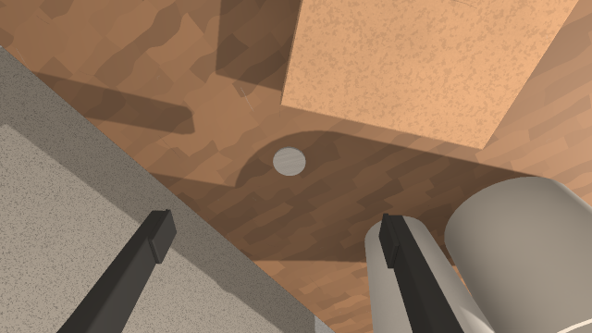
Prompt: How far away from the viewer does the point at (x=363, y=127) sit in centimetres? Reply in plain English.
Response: Roughly 17.5 cm from the viewpoint.

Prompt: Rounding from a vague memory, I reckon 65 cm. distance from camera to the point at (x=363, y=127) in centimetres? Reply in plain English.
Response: Its depth is about 17.5 cm.

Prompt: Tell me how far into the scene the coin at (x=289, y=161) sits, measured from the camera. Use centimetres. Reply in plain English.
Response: Close to 18.6 cm.

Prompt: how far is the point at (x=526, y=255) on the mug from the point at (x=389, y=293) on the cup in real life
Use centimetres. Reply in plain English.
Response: Somewhere around 7.2 cm.

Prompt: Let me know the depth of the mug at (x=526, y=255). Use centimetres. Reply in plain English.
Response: The depth is 15.4 cm.

